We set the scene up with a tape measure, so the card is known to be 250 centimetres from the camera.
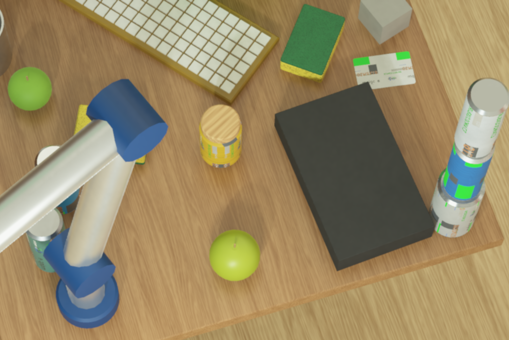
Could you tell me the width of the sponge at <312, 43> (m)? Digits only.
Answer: 0.07
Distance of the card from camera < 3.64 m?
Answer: Yes
